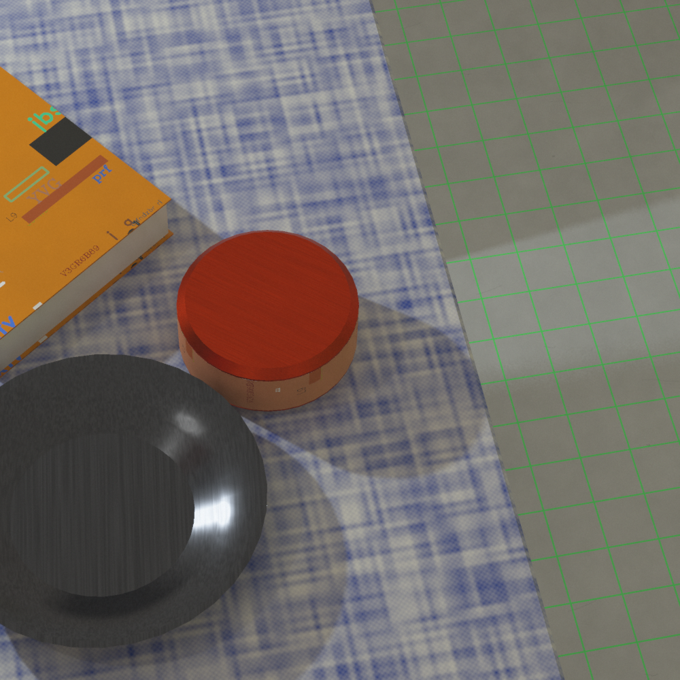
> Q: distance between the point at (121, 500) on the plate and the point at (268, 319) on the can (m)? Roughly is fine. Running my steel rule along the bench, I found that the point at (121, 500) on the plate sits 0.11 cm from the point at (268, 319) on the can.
That 0.11 cm doesn't fit this picture. I'd estimate 0.11 m.
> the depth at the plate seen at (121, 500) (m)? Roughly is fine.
0.97 m
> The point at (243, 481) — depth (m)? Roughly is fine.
0.96 m
